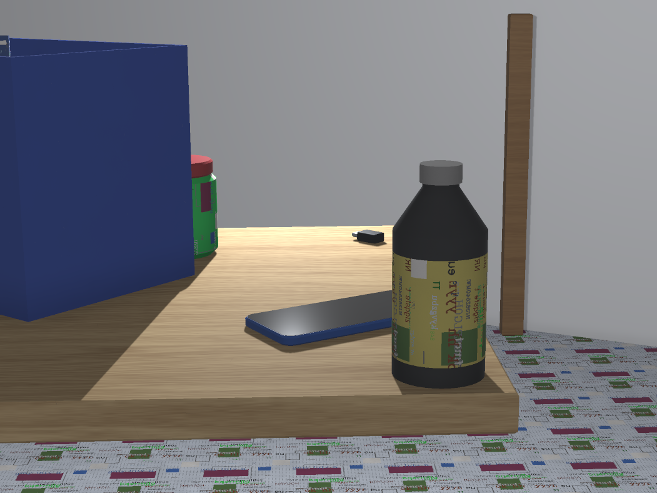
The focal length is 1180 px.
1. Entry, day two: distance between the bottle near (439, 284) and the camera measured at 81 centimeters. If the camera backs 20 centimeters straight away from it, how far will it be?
101 centimeters.
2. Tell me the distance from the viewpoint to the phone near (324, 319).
Around 96.6 centimeters.
